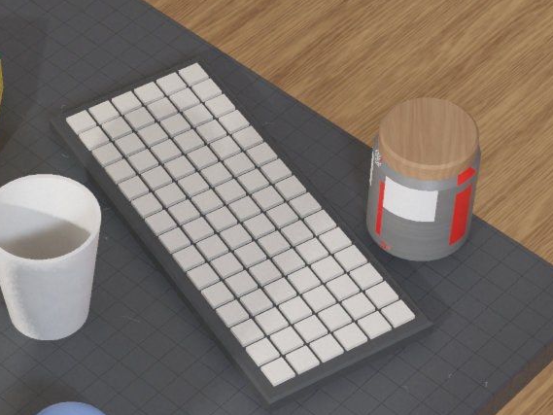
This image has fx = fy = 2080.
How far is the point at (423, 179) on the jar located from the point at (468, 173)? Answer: about 0.03 m
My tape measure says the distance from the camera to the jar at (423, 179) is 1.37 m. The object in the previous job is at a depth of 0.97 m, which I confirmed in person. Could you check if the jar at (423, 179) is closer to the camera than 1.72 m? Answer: yep
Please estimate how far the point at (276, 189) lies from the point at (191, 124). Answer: about 0.09 m
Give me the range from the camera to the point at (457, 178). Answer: about 1.38 m
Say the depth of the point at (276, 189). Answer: about 1.46 m
